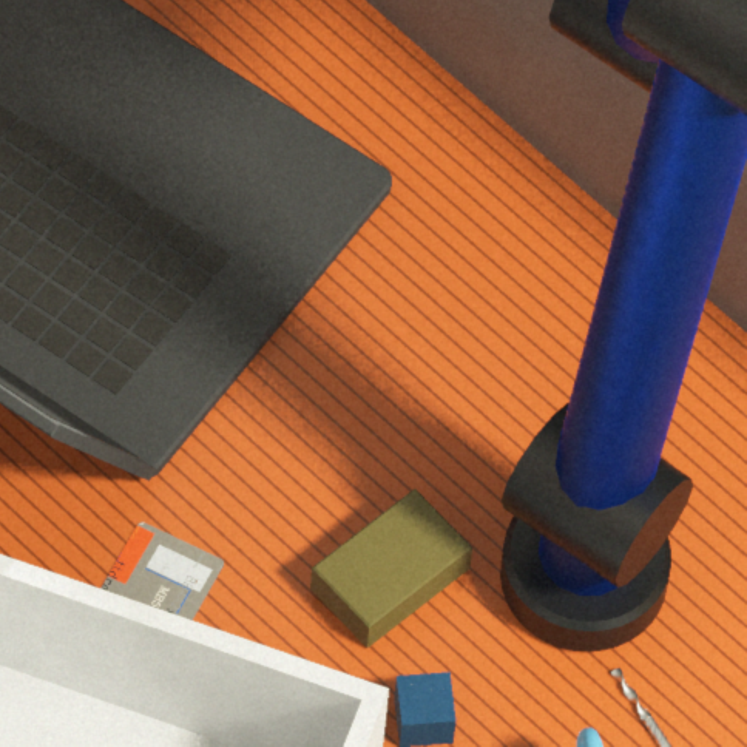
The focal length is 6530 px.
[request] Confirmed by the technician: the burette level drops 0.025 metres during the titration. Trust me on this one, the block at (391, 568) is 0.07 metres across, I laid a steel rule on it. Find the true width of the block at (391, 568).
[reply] 0.07 metres
